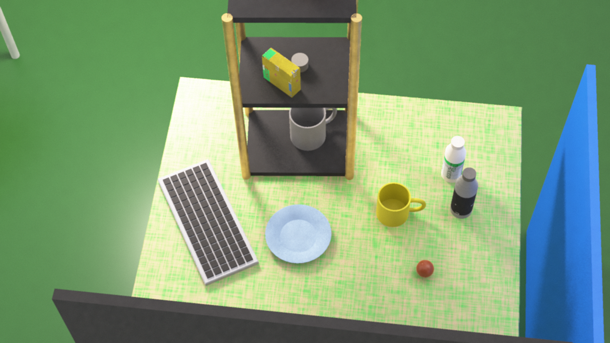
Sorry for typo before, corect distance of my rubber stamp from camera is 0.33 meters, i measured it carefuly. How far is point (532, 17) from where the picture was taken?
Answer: ~3.55 meters.
